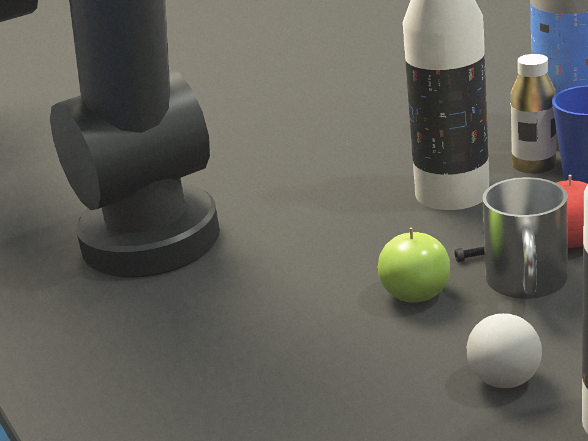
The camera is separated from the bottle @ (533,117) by 1119 millimetres.
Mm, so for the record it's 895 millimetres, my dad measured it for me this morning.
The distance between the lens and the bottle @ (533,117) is 895 millimetres.
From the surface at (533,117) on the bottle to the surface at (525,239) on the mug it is 204 millimetres.
